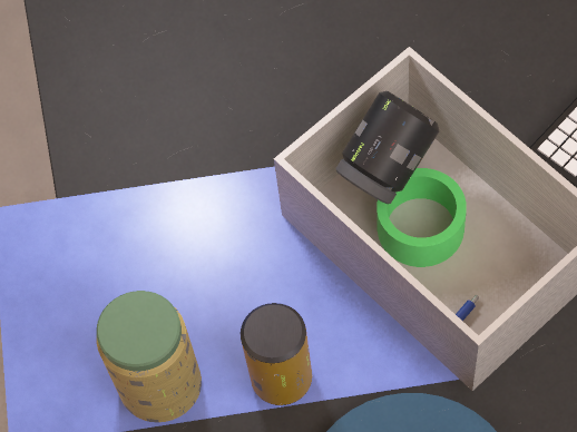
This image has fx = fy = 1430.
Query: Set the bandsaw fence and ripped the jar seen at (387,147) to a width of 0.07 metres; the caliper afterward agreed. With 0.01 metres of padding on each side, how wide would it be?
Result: 0.09 metres.
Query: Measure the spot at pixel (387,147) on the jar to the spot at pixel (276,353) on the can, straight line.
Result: 0.24 metres.
